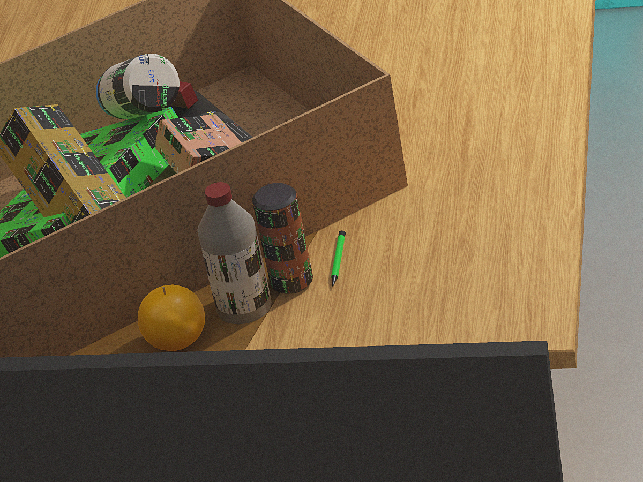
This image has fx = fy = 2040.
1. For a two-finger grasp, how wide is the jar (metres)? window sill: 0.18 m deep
Somewhere near 0.07 m.
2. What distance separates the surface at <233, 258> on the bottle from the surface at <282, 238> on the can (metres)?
The distance is about 0.07 m.
